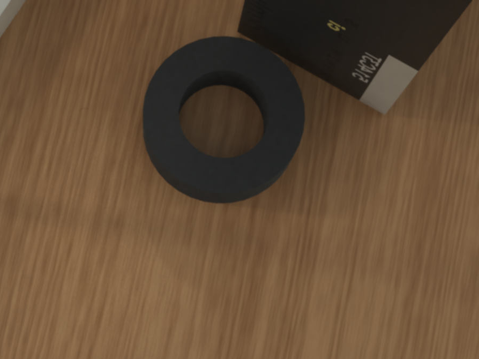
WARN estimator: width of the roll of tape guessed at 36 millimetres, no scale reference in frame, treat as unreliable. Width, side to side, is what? 57 millimetres.
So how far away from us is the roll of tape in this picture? 437 millimetres.
